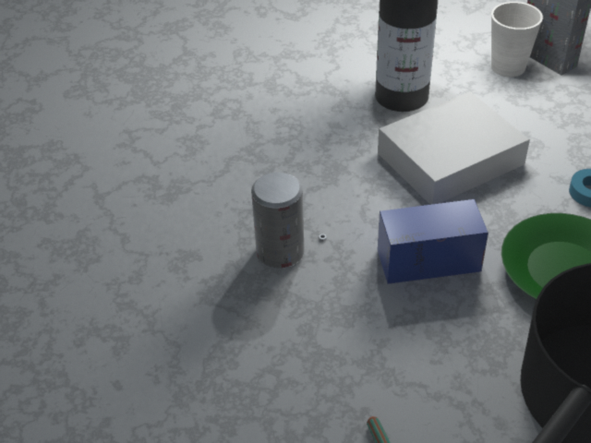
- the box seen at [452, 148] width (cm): 18.1
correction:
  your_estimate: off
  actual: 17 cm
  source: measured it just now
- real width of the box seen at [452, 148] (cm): 17
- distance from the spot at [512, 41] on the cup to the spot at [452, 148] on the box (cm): 24.5
